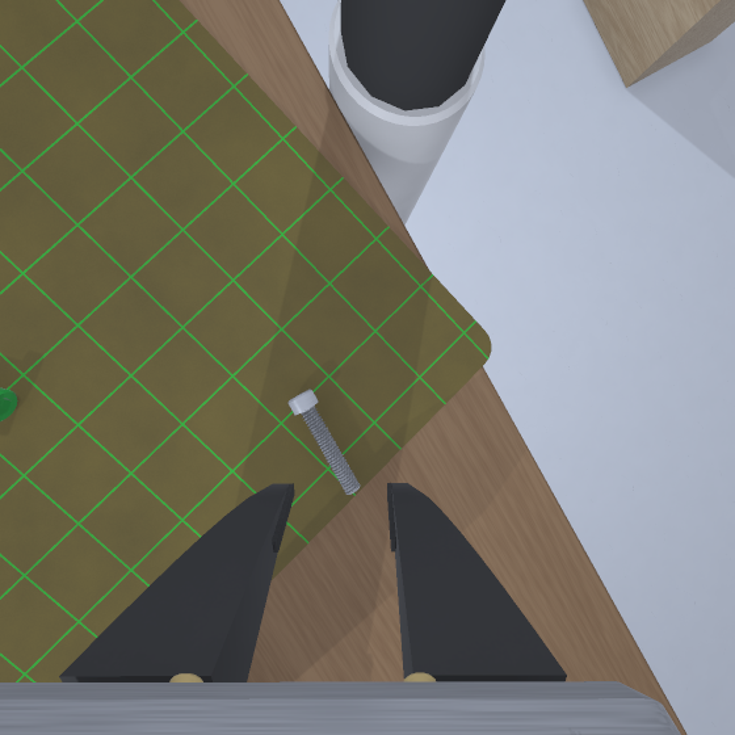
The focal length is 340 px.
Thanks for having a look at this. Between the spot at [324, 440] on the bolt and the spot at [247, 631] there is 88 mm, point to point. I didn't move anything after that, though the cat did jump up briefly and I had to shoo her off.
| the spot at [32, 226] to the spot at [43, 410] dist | 73 mm |
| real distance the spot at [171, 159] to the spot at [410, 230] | 521 mm |
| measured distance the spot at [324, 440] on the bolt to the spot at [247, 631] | 88 mm |
